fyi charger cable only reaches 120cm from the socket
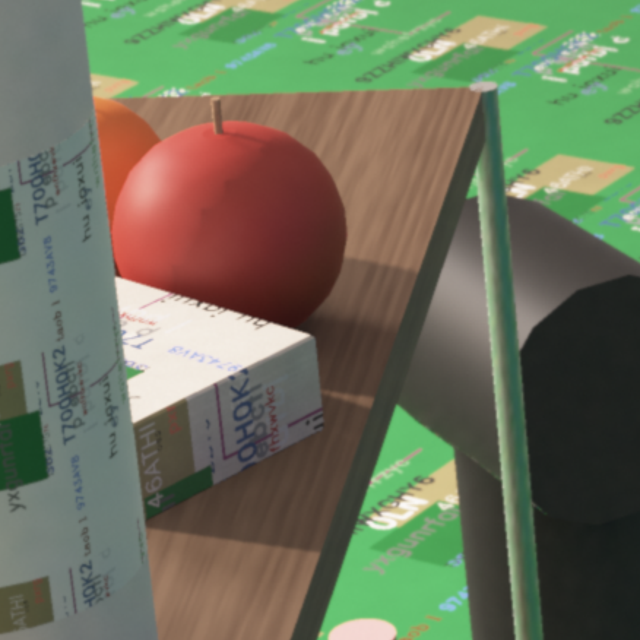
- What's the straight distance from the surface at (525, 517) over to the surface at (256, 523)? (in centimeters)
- 34.8 centimeters.
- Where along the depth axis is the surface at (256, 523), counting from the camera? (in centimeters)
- 111.9 centimeters.
